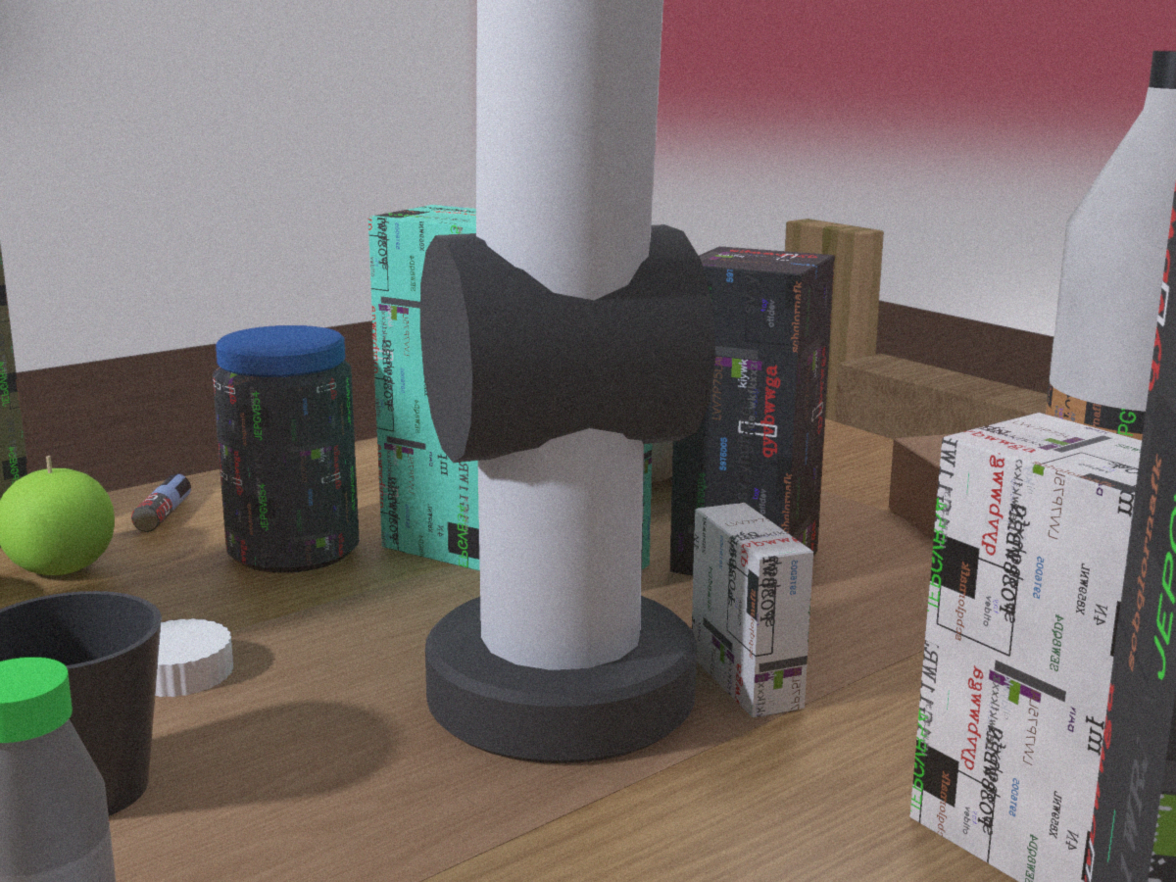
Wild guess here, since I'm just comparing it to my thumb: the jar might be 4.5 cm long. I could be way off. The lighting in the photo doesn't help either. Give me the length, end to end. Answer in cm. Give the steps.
Depth ≈ 83.9 cm
Endpoints: (279, 325), (291, 572)
Size in pixels = sqrt((291 - 279)^2 + (572 - 325)^2) = 247 px
Focal length ≈ 1380 px
Physical size = depth * size in pixels / focal length = 83.9 * 247 / 1380 = 15.0 cm
